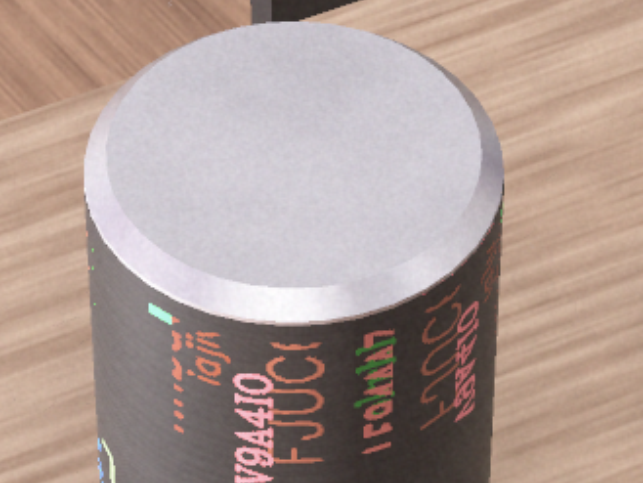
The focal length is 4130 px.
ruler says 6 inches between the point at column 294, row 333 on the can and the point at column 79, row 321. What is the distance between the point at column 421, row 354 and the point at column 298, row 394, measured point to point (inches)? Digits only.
0.9
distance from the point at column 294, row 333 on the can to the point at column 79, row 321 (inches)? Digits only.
6
